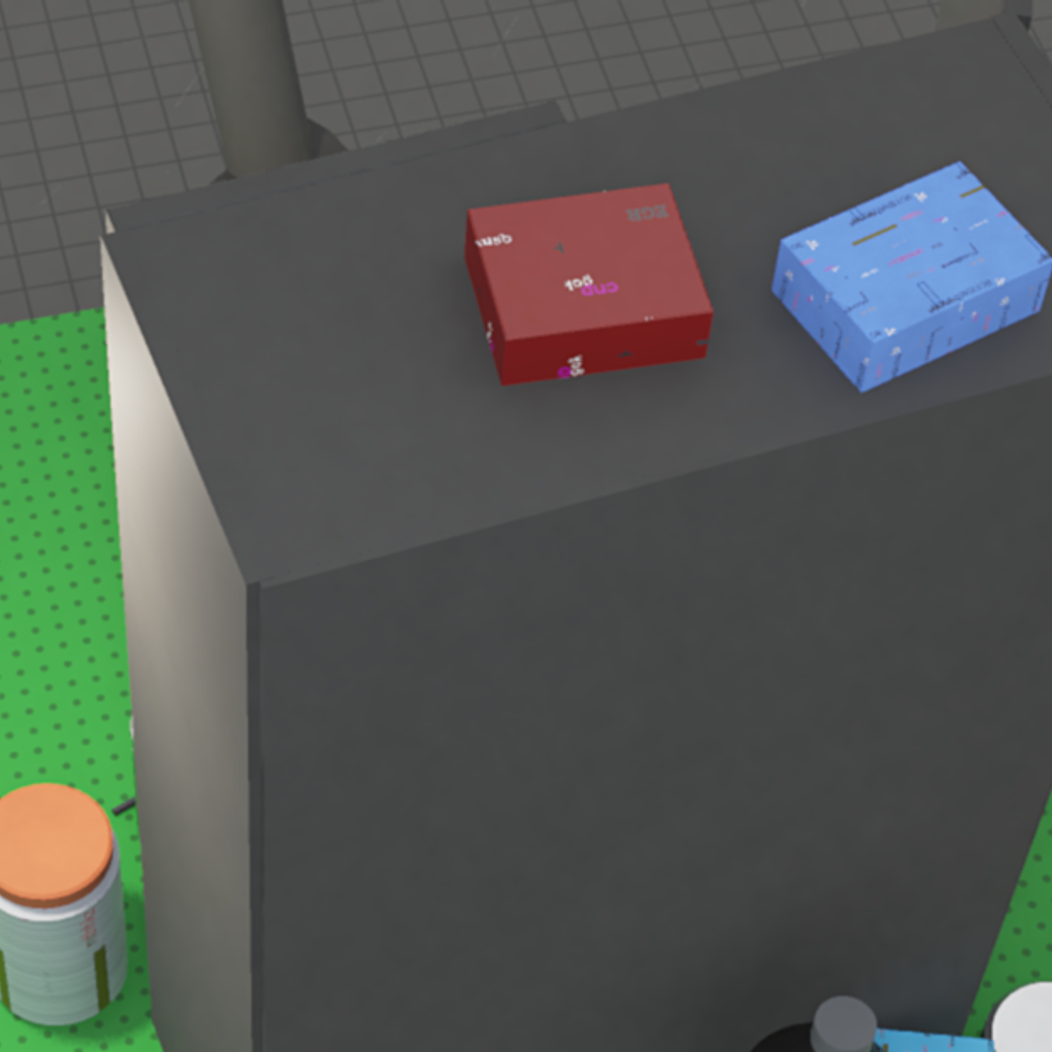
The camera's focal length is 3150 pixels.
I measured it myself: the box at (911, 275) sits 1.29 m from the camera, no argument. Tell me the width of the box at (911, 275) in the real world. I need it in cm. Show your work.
Distance from the camera = 129.0 cm (as stated)
Edge pixels: (803, 324), (1019, 225)
Size in the image = √((1019 − 803)² + (324 − 225)²) = 238 px
True size = distance from the camera × size in the image / focal length = 129.0 × 238 / 3150 = 9.7 cm
